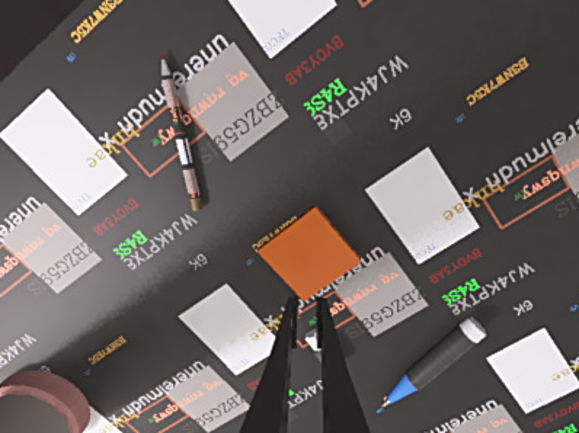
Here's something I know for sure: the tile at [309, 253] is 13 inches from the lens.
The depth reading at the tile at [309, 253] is 13 inches.
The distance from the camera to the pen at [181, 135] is 12 inches.
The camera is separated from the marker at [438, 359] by 14 inches.
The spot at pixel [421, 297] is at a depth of 14 inches.
